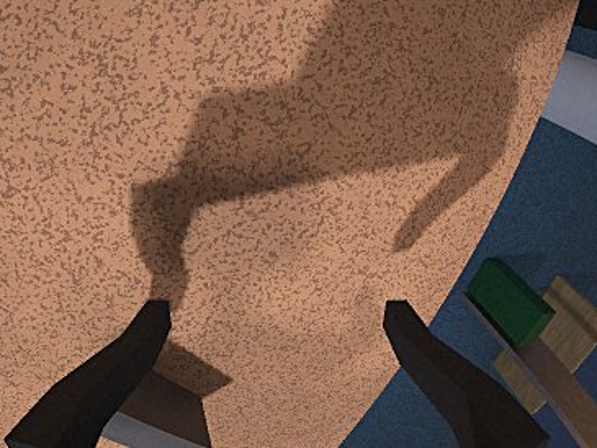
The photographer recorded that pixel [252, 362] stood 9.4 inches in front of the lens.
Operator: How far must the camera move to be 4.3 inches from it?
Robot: 5.1 inches
